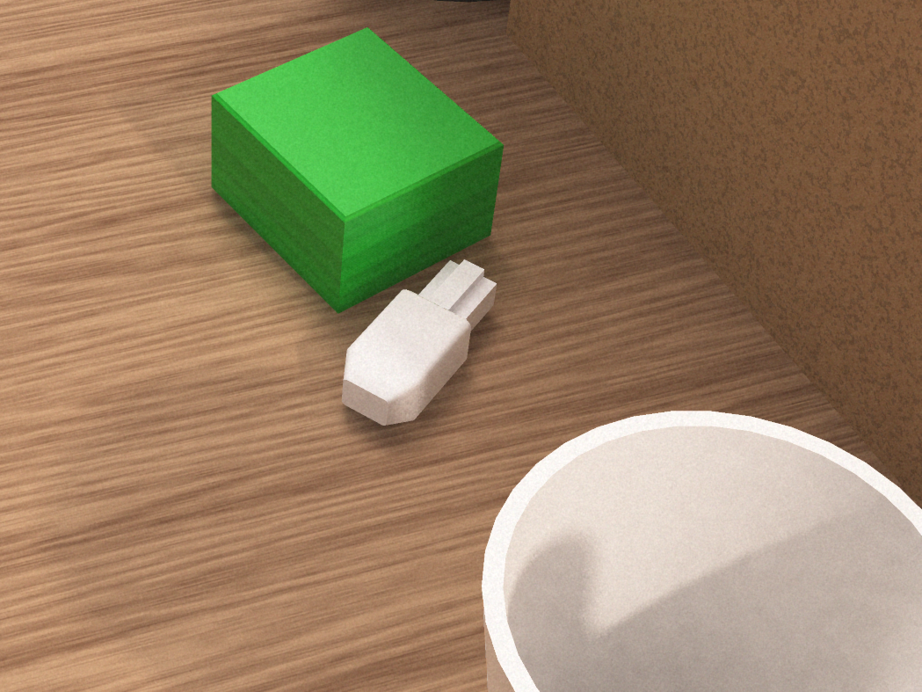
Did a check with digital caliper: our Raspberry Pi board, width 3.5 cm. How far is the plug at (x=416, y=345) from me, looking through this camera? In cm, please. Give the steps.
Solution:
True size ≈ 1.9 cm
Edge pixels: (383, 310), (455, 372)
Size in the image = √((455 − 383)² + (372 − 310)²) = 95 px
Focal length ≈ 1980 px
Distance from the camera = focal length × true size / size in the image = 1980 × 1.9 / 95 = 39.6 cm
